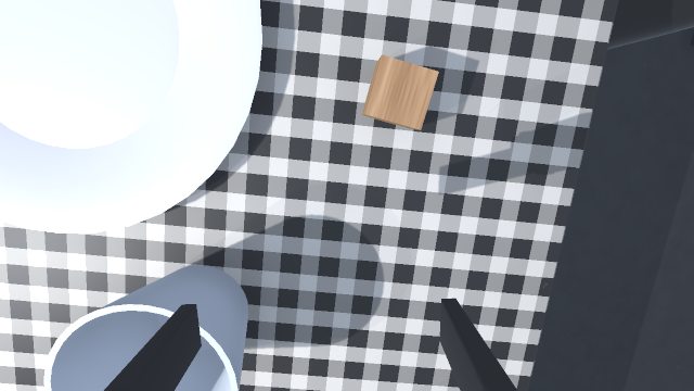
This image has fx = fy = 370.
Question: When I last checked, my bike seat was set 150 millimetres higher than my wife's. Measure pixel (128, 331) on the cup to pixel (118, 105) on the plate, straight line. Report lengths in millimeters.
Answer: 131

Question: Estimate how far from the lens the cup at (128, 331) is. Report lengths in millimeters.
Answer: 215

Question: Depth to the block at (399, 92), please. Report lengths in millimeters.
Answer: 190

